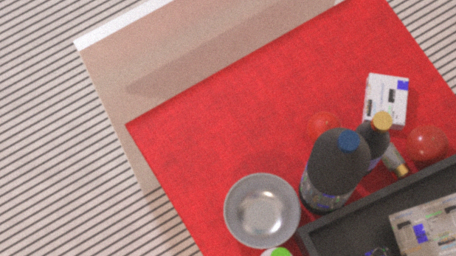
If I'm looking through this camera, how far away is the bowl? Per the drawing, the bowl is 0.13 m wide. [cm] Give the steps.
True size ~ 13.0 cm (your figure)
Endpoints: (235, 237), (289, 183)
Size in the image = sqrt((289 - 235)**2 + (237 - 183)**2) = 76 px
Focal length ~ 780 px
Depth = focal length * true size / size in the image = 780 * 13.0 / 76 = 133.4 cm
